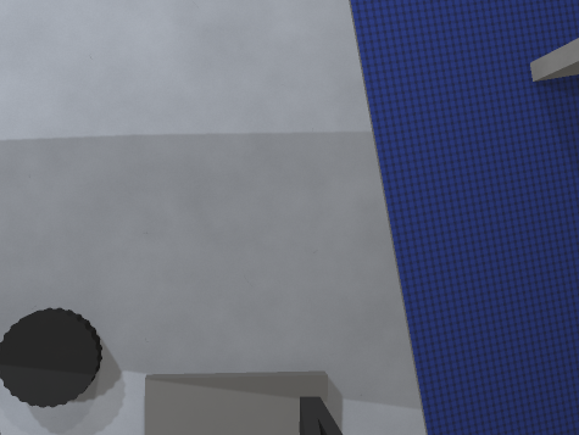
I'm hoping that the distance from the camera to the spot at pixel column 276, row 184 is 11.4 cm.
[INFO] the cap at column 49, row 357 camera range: 24.6 cm
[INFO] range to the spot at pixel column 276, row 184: 28.7 cm
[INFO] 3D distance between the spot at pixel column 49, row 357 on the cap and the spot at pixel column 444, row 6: 125 cm
